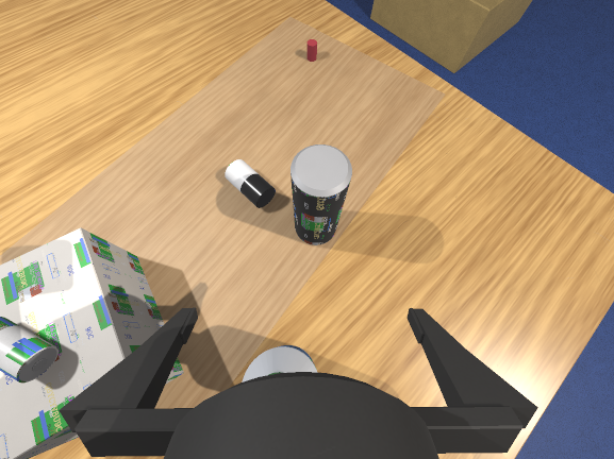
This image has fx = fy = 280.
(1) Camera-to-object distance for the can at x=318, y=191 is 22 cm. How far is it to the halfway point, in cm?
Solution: Going by the figure you gave, it's 11 cm.
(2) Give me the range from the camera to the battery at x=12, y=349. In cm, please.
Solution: 18.8 cm.
